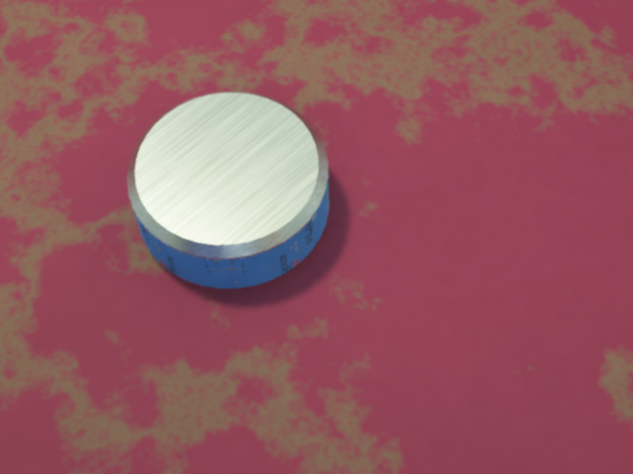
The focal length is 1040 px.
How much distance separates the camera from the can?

0.428 m.

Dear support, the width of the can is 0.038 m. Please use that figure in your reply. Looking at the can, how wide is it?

0.038 m.

